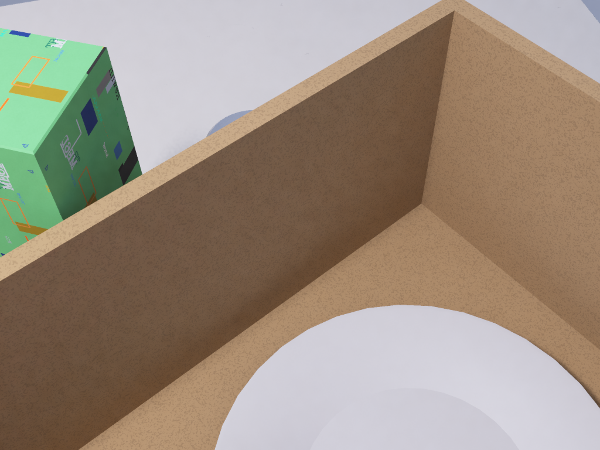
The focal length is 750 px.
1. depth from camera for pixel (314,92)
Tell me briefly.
Around 0.374m.
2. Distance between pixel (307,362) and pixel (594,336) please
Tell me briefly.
approx 0.179m
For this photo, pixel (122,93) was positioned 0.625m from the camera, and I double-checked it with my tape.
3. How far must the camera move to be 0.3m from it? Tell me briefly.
That comes to 0.325m.
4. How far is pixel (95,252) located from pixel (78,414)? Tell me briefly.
I get 0.123m.
